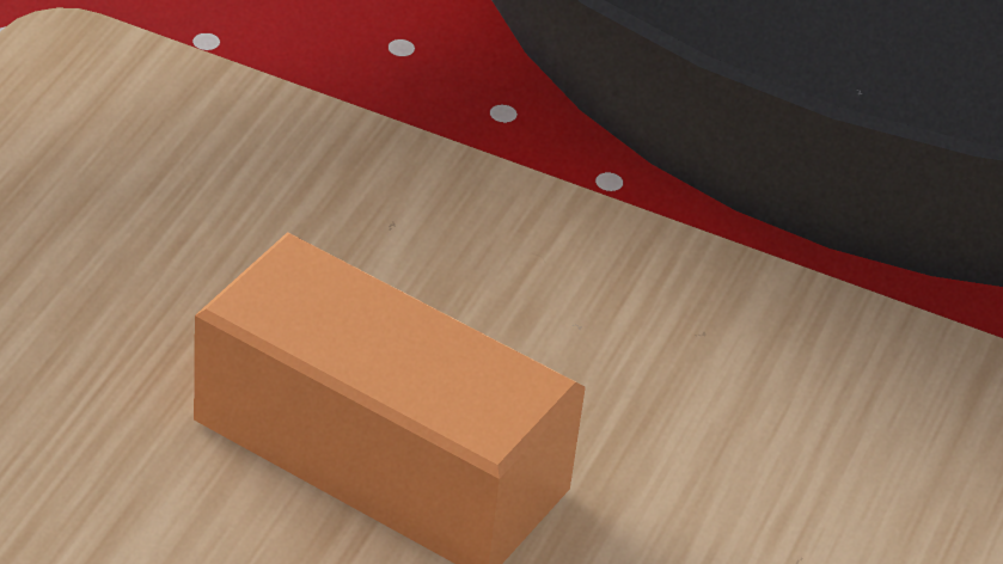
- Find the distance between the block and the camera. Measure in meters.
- 0.392 meters
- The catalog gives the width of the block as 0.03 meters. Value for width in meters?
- 0.03 meters
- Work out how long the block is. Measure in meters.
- 0.056 meters
